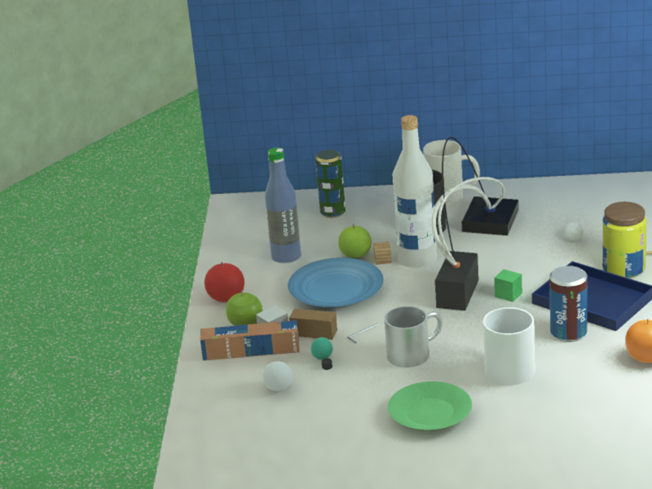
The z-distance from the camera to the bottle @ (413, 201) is 10.8 ft.
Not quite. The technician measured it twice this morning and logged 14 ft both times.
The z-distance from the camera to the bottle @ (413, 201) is 14 ft.
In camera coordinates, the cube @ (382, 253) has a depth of 14.3 ft.
